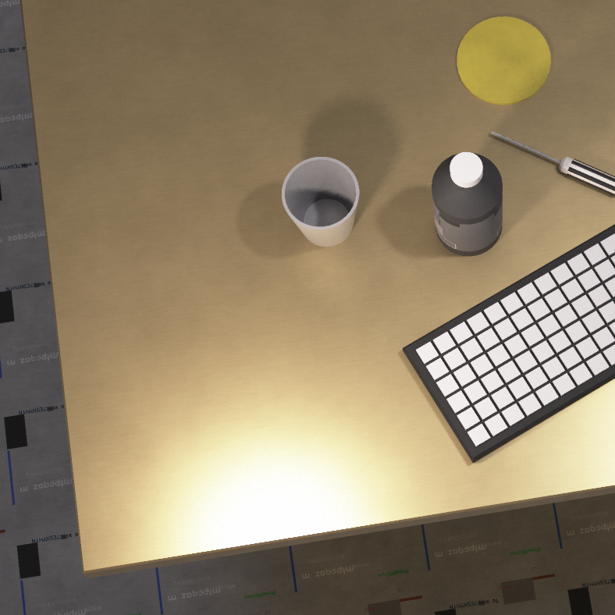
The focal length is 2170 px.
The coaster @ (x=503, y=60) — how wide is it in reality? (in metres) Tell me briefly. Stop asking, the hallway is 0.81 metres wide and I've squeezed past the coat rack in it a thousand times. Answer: Somewhere near 0.09 metres.
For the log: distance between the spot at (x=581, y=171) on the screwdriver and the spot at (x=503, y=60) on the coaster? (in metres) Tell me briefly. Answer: Roughly 0.15 metres.
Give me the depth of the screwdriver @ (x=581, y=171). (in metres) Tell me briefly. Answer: I'd estimate 2.13 metres.
